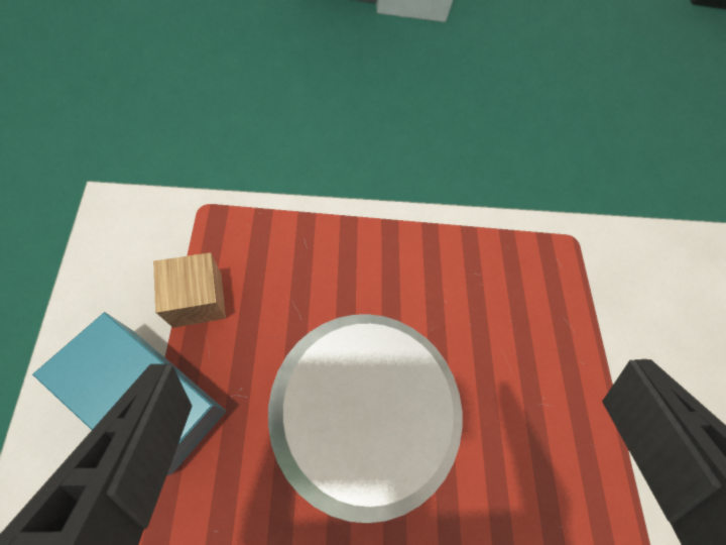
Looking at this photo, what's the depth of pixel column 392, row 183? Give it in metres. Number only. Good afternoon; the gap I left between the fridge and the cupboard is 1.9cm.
1.228
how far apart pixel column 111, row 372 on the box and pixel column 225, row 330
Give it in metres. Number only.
0.064
